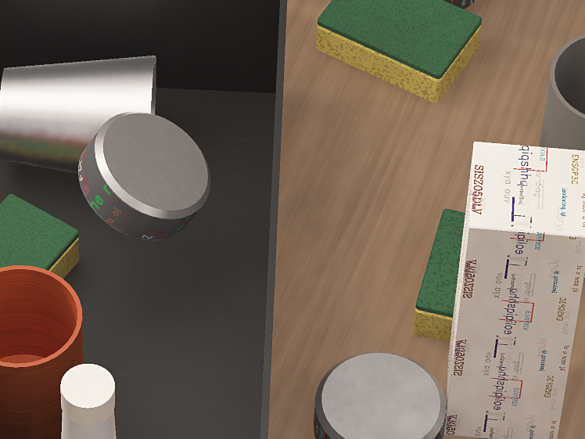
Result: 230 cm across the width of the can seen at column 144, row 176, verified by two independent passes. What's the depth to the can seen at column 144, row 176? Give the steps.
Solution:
230 cm can't be right, so I'll go by the picture.
True size ≈ 8.4 cm
Opposite edges: (94, 137), (194, 214)
Size in the image = sqrt((194 - 94)^2 + (214 - 137)^2) = 126 px
Focal length ≈ 3330 px
Depth = focal length * true size / size in the image = 3330 * 8.4 / 126 = 222.0 cm
